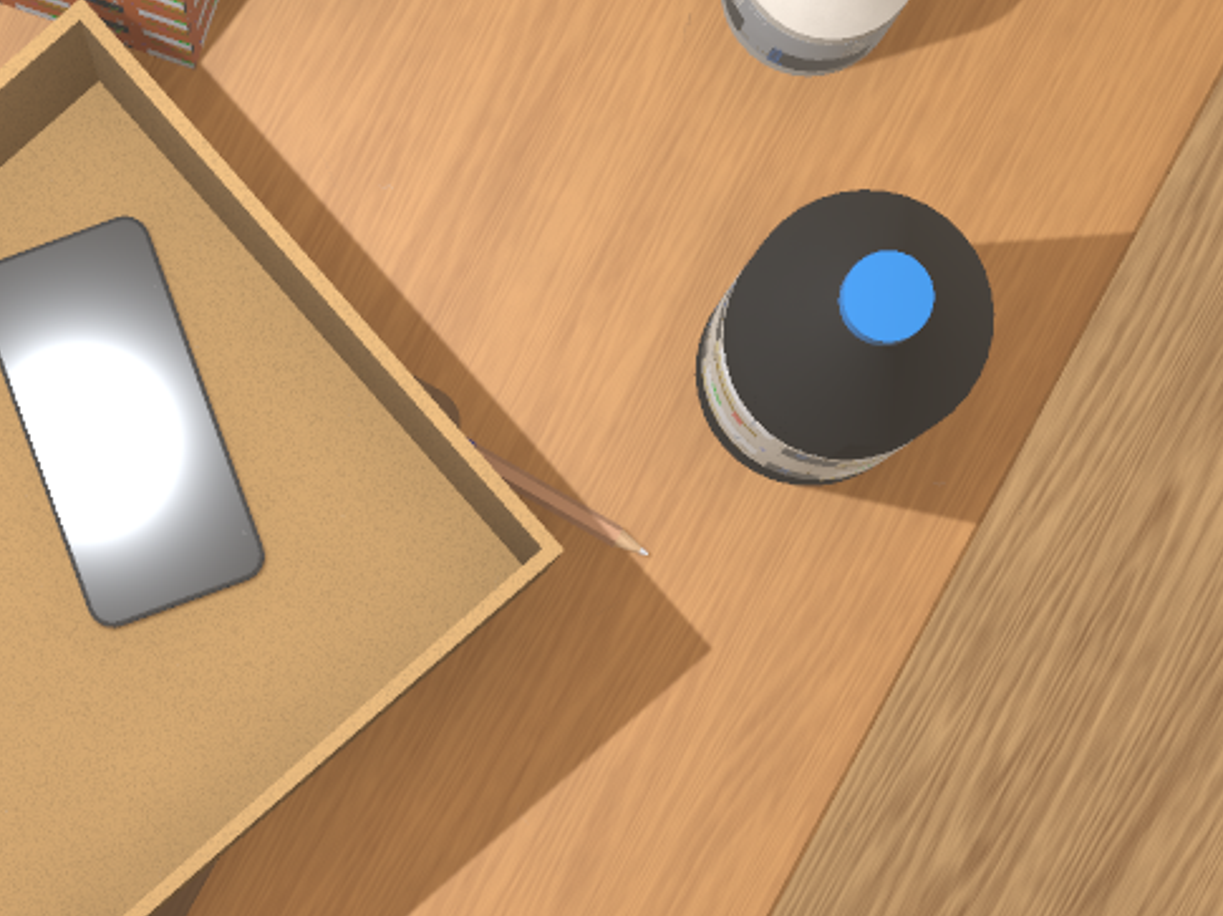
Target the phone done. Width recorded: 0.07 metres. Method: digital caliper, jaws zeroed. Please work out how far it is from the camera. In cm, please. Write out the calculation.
True size = 7.0 cm (given)
Opposite edges: (31, 453), (206, 389)
Size in pixels = √((206 - 31)² + (453 - 389)²) = 186 px
Focal length ≈ 5720 px
Depth = focal length · true size / size in pixels = 5720 · 7.0 / 186 = 215.3 cm
